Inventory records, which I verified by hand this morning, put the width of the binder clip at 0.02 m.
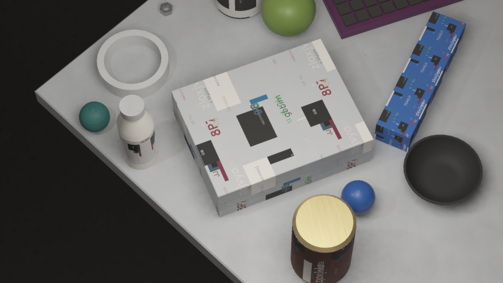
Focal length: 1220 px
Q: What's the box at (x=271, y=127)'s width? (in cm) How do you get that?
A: Depth ≈ 153.8 cm
Edges: (192, 155), (351, 96)
Span in the image = √((351 − 192)² + (155 − 96)²) = 170 px
True span = depth × span in the image / focal length = 153.8 × 170 / 1220 = 21.4 cm
